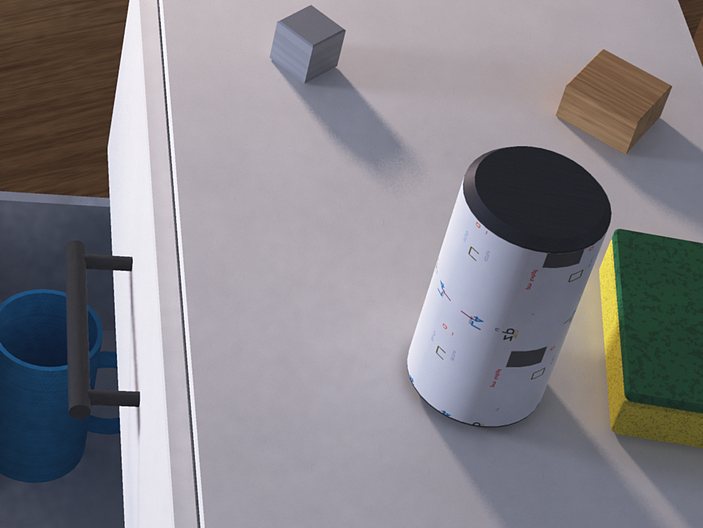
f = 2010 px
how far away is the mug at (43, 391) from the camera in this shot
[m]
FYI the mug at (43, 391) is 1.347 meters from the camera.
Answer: 1.347 meters
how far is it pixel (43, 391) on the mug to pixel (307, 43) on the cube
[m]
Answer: 0.313 meters
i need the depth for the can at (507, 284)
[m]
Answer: 0.98 meters
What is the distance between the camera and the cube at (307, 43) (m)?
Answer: 1.213 meters
